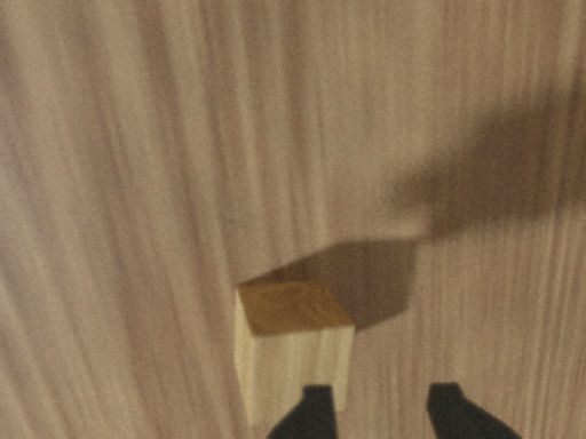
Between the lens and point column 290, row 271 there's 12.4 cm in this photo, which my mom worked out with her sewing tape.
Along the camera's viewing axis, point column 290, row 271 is 12.4 cm out.
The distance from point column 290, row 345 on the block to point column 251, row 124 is 5.5 cm.
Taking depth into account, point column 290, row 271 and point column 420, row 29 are 7.4 cm apart.
